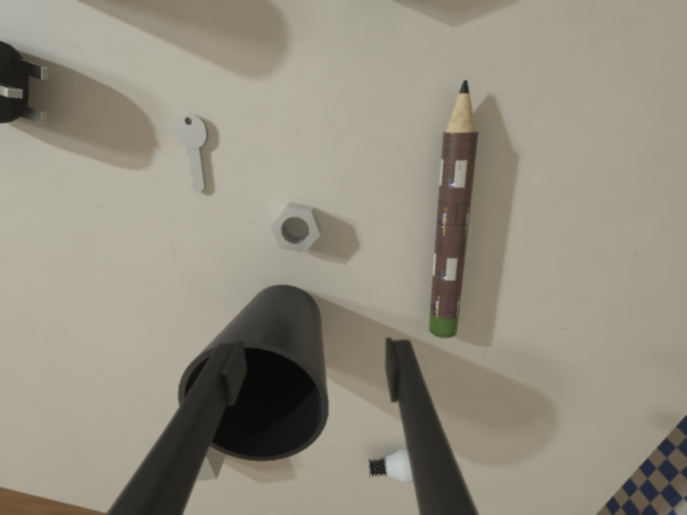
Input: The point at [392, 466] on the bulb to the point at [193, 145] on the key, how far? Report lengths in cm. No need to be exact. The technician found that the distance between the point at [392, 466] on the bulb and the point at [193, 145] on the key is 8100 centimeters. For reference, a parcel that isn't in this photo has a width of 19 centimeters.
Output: 8100 centimeters can't be right. It looks like about 26 centimeters.
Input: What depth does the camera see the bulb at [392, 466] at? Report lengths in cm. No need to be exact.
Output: 27 centimeters
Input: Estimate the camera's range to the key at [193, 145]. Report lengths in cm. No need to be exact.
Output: 20 centimeters
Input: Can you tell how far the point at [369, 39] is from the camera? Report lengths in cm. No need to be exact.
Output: 18 centimeters
